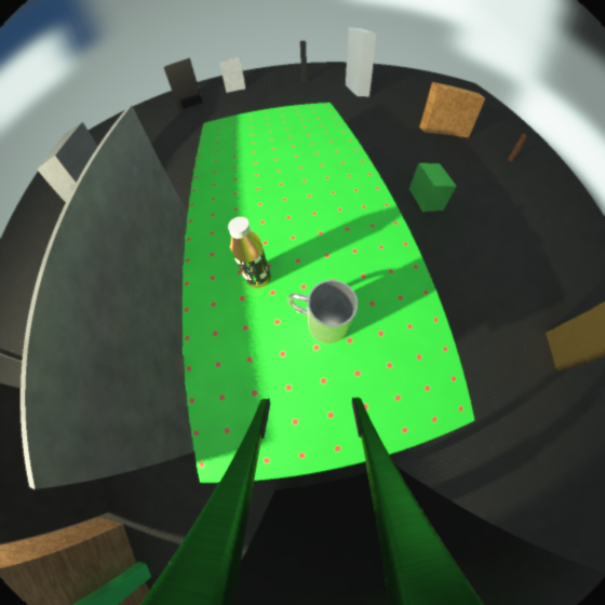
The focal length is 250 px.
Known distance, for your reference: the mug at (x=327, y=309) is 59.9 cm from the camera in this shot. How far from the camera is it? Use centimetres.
59.9 cm
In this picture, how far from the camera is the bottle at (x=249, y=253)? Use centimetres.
49.4 cm
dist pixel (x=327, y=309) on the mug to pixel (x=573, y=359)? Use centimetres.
210.6 cm
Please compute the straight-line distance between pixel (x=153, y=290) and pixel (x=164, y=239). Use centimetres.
33.7 cm
